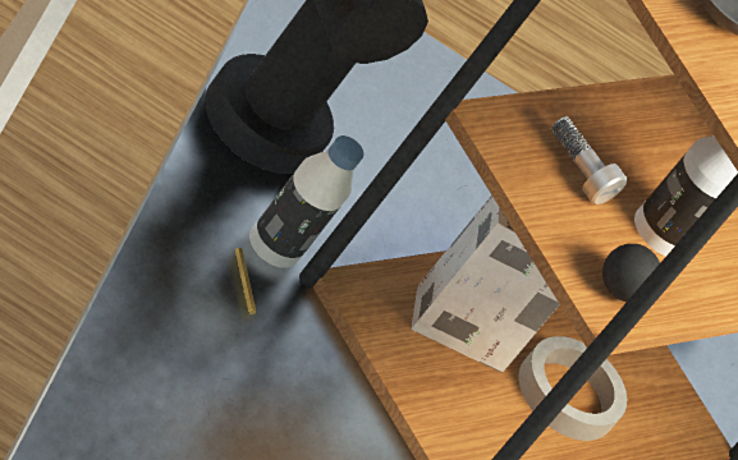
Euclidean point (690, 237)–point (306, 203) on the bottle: 0.45 m
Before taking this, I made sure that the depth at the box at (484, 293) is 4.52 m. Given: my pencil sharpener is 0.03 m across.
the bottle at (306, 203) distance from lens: 4.49 m
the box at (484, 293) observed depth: 4.52 m
